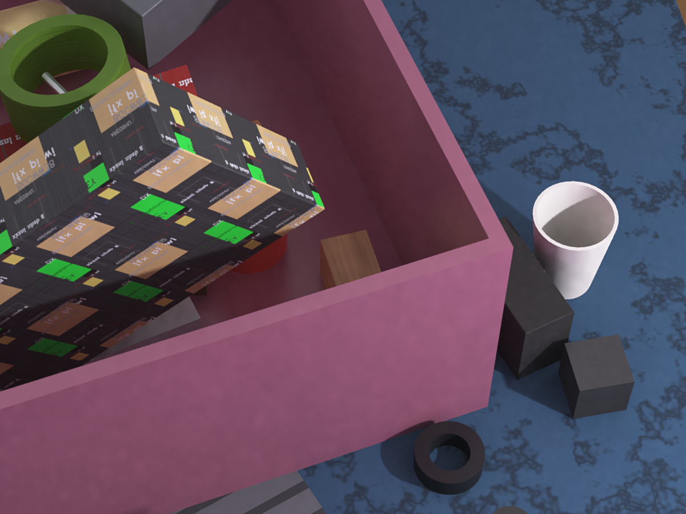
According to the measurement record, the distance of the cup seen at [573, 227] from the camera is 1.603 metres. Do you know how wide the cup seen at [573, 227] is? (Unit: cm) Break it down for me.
Depth = 160.3 cm, as given
Opposite edges: (532, 220), (604, 254)
Size in pixels = sqrt((604 - 532)^2 + (254 - 220)^2) = 80 px
Focal length: about 1750 px
Actual size = depth * size in pixels / focal length = 160.3 * 80 / 1750 = 7.3 cm
